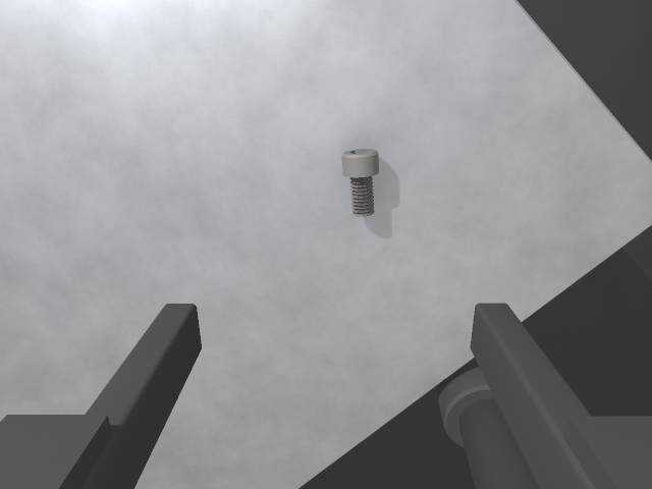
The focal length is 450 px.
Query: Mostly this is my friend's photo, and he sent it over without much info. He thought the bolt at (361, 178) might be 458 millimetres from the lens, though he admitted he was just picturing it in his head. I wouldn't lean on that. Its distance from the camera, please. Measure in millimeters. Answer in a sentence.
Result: The bolt at (361, 178) has a depth from the camera of 377 mm.
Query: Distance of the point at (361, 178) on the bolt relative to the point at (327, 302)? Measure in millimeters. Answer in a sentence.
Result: A string stretched from the point at (361, 178) on the bolt to the point at (327, 302) would measure 137 mm.
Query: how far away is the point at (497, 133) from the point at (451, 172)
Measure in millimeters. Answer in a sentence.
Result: From the point at (451, 172) to the point at (497, 133) it is 48 mm.
